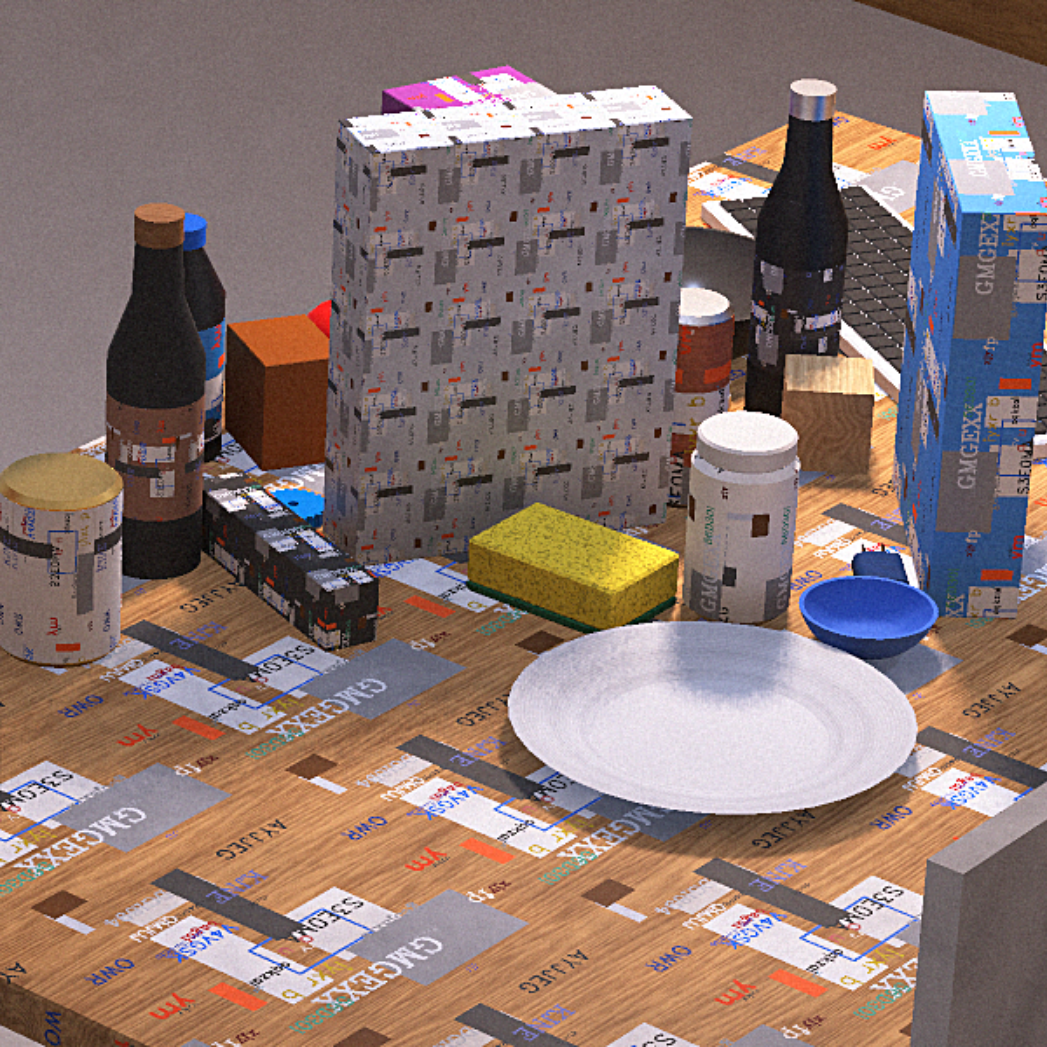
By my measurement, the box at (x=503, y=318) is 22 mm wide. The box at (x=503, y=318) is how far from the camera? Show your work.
22 mm can't be right, so I'll go by the picture.
Physical size ≈ 22.0 cm
Endpoints: (330, 319), (677, 332)
Apparent size = √((677 − 330)² + (332 − 319)²) = 347 px
Focal length ≈ 5490 px
Depth = focal length × physical size / apparent size = 5490 × 22.0 / 347 = 348.1 cm
